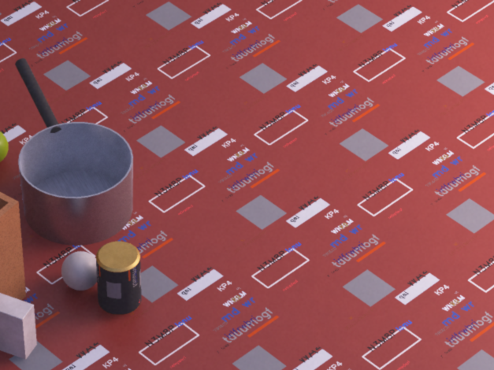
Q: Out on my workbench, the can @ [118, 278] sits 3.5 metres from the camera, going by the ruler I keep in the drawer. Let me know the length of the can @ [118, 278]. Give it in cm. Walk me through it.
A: Depth ≈ 350.0 cm (given)
Opposite edges: (117, 241), (119, 314)
Size in the image = √((119 - 117)² + (314 - 241)²) = 73 px
Focal length ≈ 2260 px
True size = depth × size in the image / focal length = 350.0 × 73 / 2260 = 11.3 cm
